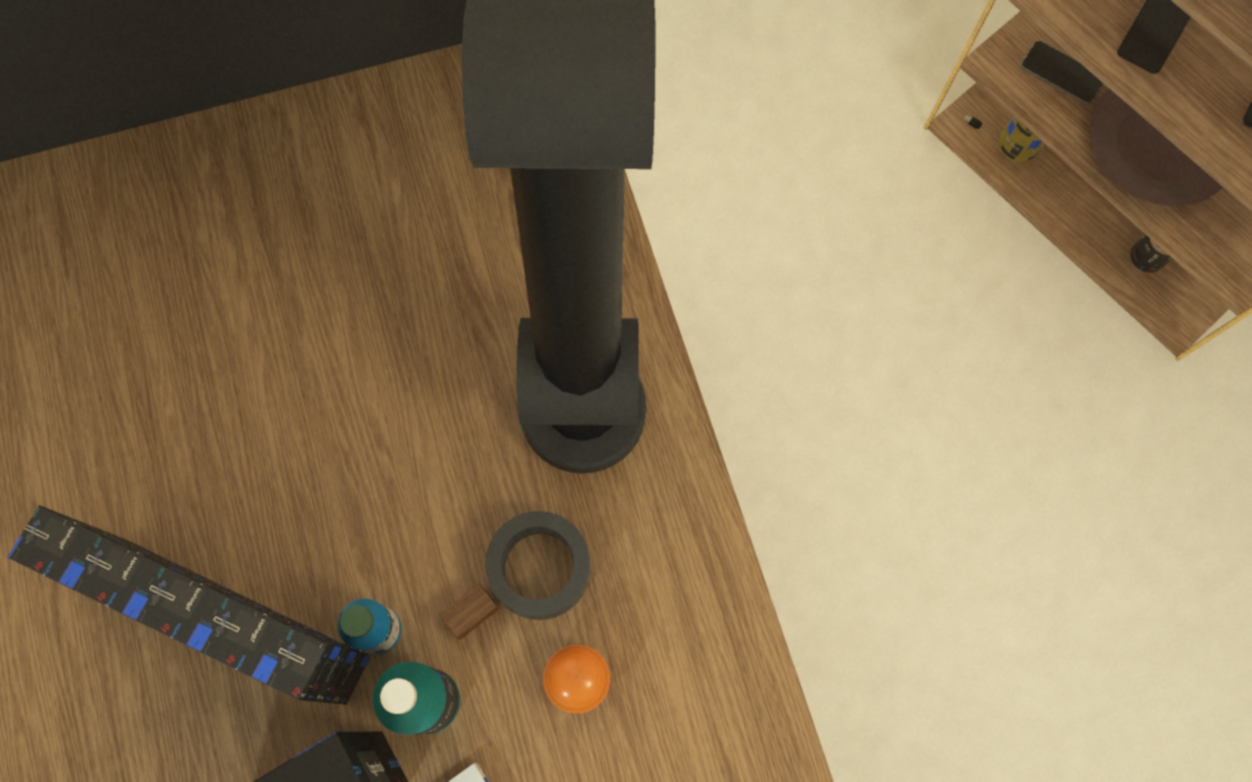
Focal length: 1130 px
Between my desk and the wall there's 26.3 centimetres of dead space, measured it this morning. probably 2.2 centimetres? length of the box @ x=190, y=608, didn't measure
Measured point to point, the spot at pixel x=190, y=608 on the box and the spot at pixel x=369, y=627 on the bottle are 16.7 centimetres apart.
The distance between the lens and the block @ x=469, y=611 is 118.3 centimetres.
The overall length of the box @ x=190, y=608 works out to 34.4 centimetres.
